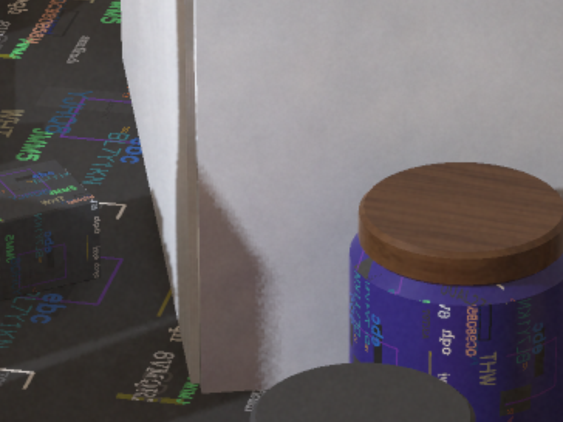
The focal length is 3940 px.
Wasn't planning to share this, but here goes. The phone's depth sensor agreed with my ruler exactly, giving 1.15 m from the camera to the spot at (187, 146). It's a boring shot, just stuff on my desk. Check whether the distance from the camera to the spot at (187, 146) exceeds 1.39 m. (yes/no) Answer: No.
